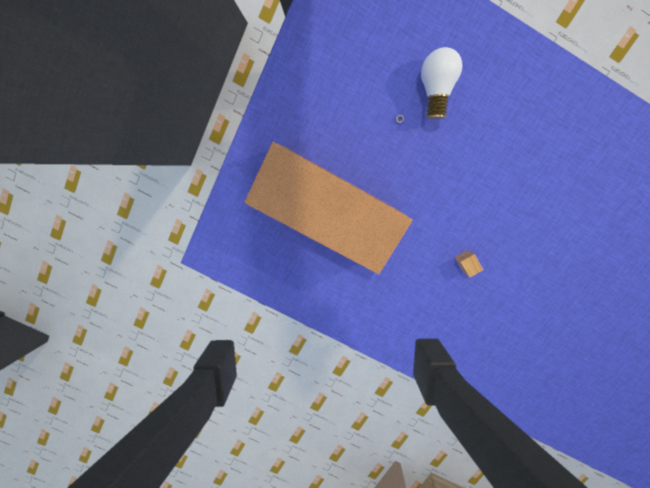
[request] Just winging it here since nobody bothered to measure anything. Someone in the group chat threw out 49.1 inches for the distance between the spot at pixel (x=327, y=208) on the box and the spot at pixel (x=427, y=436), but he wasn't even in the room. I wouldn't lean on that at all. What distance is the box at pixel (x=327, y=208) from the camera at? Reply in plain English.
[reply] It's 14.2 inches away.
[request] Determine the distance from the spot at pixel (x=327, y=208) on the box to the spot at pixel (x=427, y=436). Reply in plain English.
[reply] It's about 59.7 inches.
